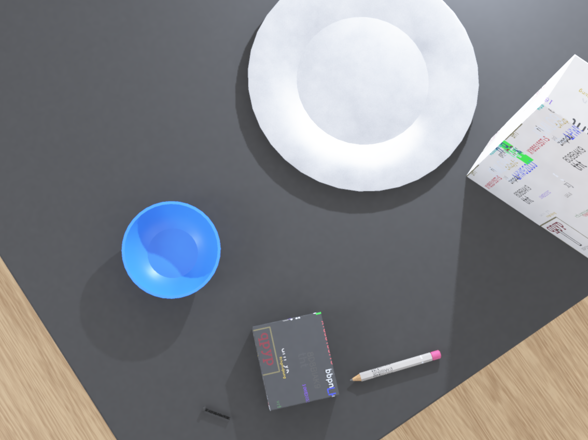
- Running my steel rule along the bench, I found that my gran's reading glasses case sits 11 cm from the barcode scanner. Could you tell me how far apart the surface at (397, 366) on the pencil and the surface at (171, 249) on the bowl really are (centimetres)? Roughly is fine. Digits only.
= 28
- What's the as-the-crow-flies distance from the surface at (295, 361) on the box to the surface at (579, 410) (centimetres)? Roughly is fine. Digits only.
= 112
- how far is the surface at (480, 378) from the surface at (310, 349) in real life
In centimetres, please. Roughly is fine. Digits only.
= 102
